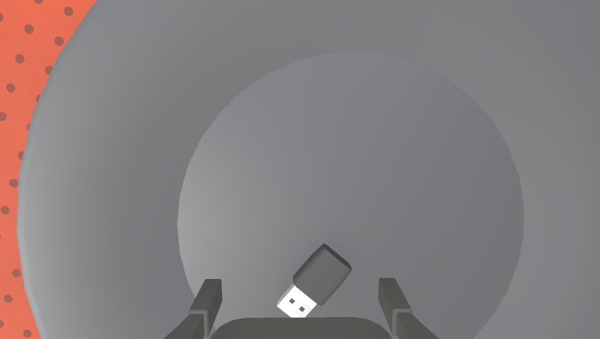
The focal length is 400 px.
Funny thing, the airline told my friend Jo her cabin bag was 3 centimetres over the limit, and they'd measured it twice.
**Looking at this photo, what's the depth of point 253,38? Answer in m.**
0.149 metres

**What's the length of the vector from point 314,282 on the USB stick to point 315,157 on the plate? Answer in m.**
0.05 metres

